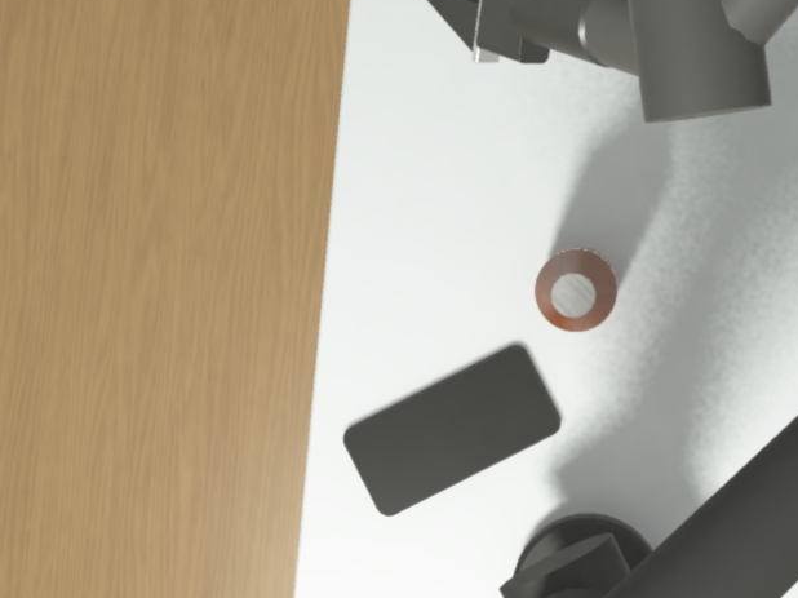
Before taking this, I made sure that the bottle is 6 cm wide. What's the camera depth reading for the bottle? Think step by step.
Physical size ≈ 6.0 cm (from the question)
Endpoints: (535, 289), (616, 289)
Size in pixels = 616 − 535 = 81 px
Focal length ≈ 2310 px
Depth = focal length × physical size / size in pixels = 2310 × 6.0 / 81 = 171.1 cm
